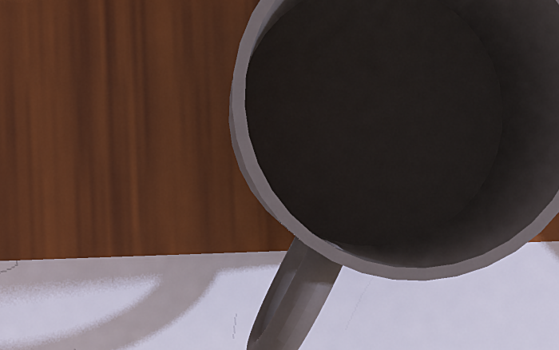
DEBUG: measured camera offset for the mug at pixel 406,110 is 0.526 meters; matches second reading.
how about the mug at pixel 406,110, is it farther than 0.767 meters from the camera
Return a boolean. False
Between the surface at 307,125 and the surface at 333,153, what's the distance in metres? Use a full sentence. The distance from the surface at 307,125 to the surface at 333,153 is 0.014 meters.
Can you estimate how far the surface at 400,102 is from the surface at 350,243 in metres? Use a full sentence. The 3D distance between the surface at 350,243 and the surface at 400,102 comes to 0.055 meters.
